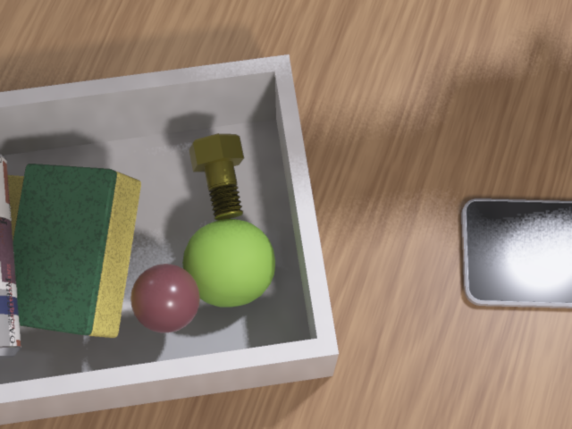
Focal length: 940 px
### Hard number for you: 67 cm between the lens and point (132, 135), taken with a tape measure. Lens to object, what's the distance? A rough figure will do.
67 cm

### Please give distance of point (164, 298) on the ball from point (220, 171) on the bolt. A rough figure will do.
roughly 9 cm

